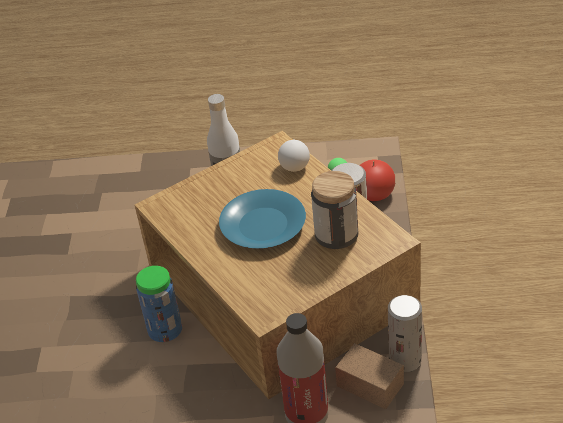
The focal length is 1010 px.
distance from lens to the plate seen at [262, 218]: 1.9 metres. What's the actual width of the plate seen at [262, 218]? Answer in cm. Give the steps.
Distance from the camera ≈ 190.0 cm (from the question)
Edge pixels: (219, 223), (305, 214)
Size in pixels = √((305 − 219)² + (223 − 214)²) = 86 px
Real size = distance from the camera × size in pixels ÷ focal length = 190.0 × 86 ÷ 1010 = 16.2 cm
